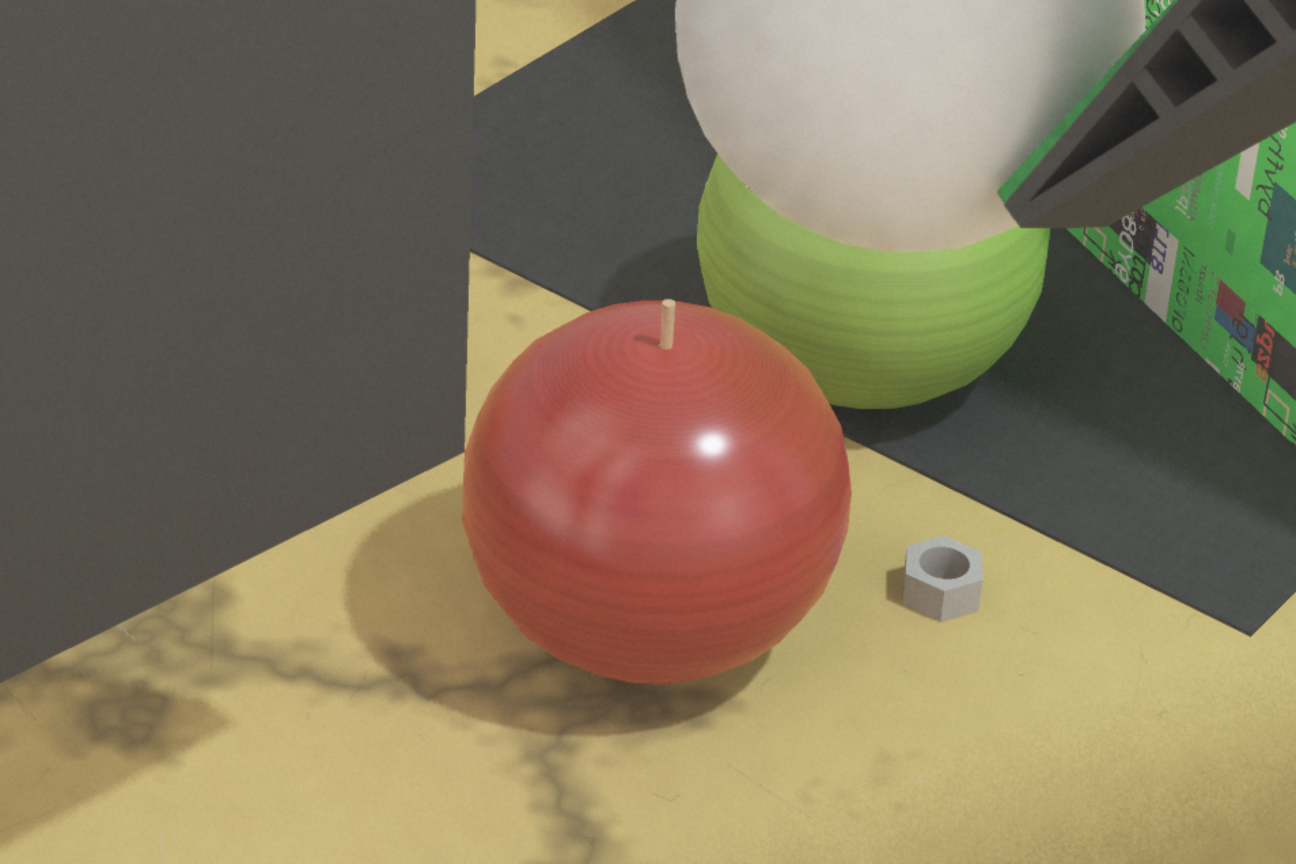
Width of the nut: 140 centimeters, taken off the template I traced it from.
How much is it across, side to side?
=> About 1.6 centimeters, going by the photo. Is 140 centimeters a typo?
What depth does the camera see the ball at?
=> 38 centimeters
